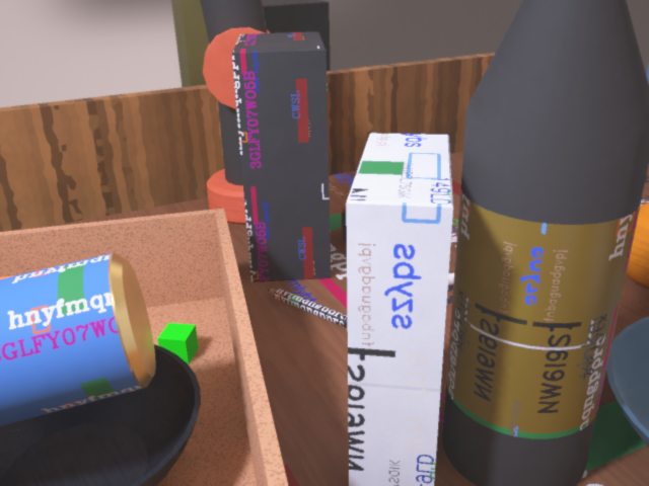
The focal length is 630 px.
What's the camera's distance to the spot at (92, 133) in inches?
Depth: 26.8 inches.
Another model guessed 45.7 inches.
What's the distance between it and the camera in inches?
26.8 inches, roughly.
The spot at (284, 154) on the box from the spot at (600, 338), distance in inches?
About 10.7 inches.
